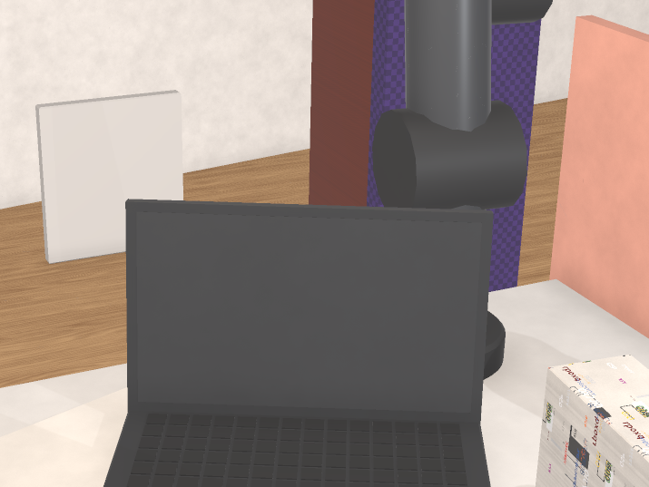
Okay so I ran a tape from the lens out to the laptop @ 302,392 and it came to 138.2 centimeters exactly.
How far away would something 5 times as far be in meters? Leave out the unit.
6.91
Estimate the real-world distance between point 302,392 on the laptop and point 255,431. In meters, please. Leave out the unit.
0.067
